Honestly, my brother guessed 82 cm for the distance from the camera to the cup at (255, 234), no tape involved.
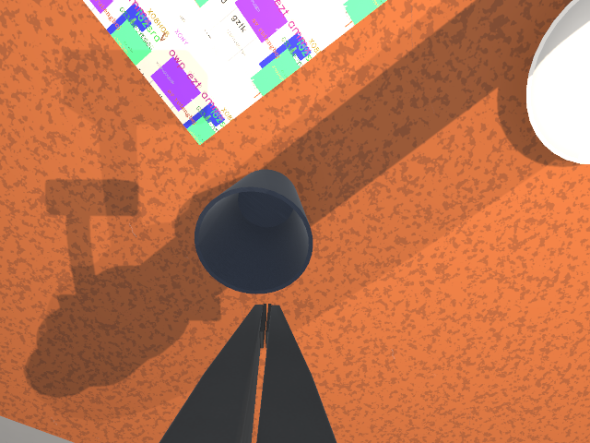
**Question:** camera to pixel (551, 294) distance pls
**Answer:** approx. 35.7 cm

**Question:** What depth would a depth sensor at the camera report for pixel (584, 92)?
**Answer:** approx. 28.2 cm

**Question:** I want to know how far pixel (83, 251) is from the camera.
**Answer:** approx. 35.3 cm

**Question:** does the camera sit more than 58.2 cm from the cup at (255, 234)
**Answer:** no

